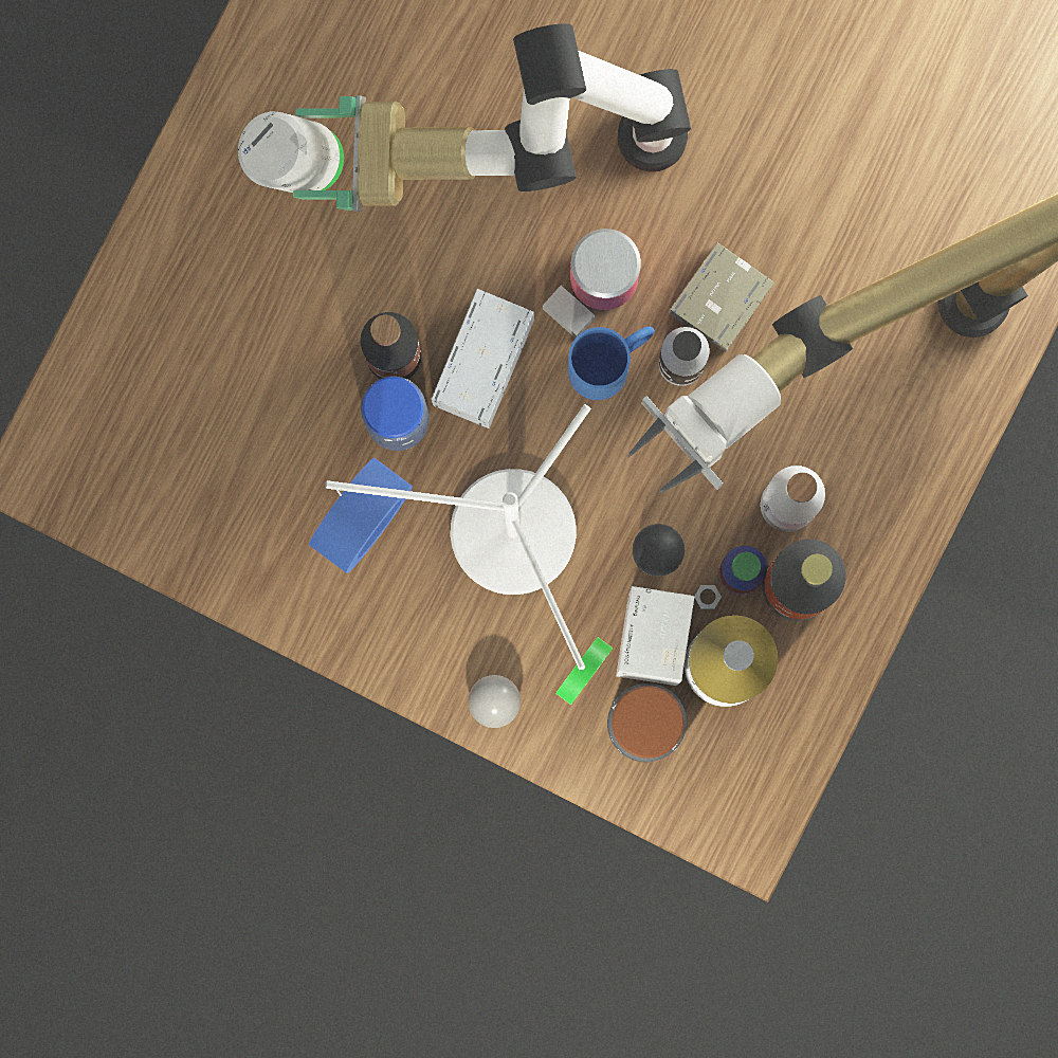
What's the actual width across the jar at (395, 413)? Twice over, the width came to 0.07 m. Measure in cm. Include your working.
Physical size = 7.0 cm (given)
There's nothing to calculate: the width is 7.0 cm.
